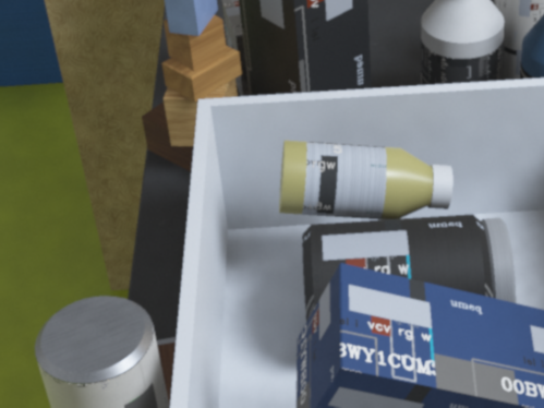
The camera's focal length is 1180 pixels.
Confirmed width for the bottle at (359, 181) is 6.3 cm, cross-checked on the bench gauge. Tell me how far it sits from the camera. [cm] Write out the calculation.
Real span = 6.3 cm (your figure)
Edges: (364, 217), (368, 146)
Apparent span = √((368 - 364)² + (217 - 146)²) = 71 px
Depth = focal length × real span / apparent span = 1180 × 6.3 / 71 = 104.7 cm
